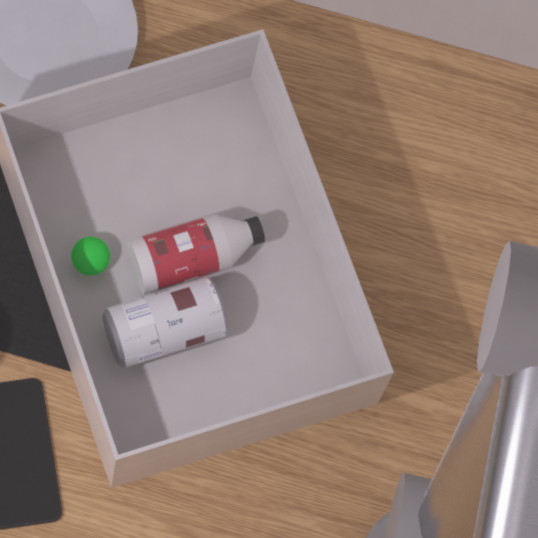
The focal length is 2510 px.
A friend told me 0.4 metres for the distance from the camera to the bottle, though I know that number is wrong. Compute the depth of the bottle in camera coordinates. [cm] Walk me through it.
True size ≈ 5.9 cm
Edges: (189, 222), (205, 275)
Size in the image = √((205 − 189)² + (275 − 222)²) = 55 px
Distance = focal length × true size / size in the image = 2510 × 5.9 / 55 = 269.3 cm
